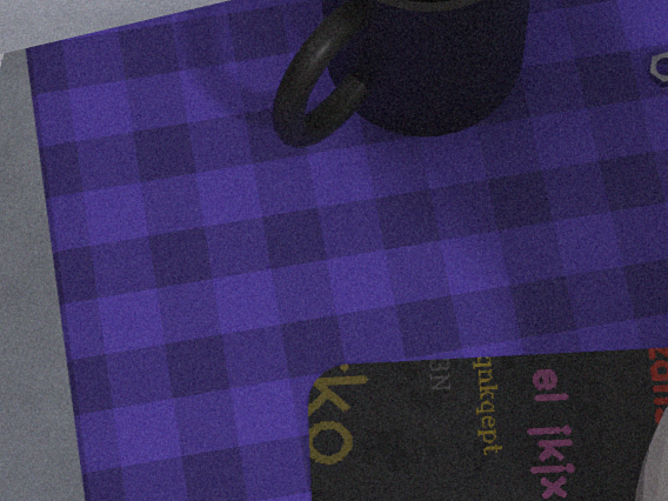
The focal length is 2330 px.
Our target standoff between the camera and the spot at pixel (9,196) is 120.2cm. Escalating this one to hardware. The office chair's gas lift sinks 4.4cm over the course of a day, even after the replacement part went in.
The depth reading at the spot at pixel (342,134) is 76.6cm.
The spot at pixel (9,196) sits 155.2cm from the camera.
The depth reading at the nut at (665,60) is 76.9cm.
